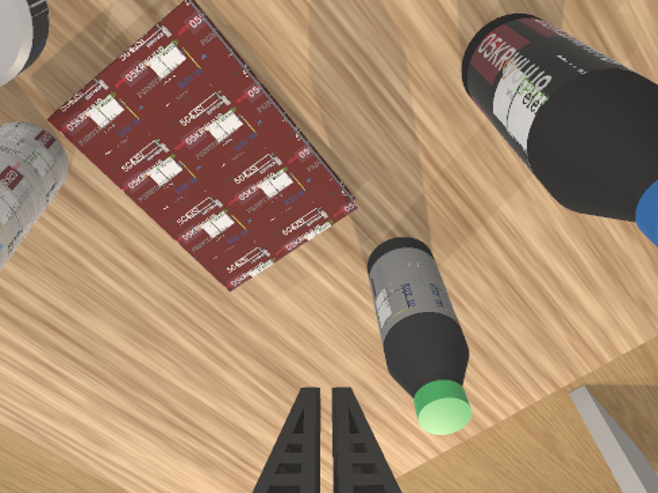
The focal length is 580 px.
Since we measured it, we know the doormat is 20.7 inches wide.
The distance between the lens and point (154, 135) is 14.3 inches.
